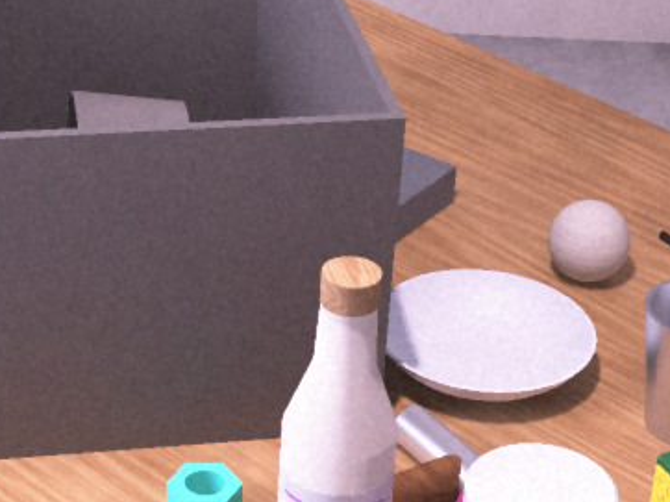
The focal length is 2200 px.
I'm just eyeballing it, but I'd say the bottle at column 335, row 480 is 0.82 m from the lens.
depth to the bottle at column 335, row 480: 1.12 m
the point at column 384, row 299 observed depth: 1.32 m
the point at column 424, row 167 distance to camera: 1.6 m
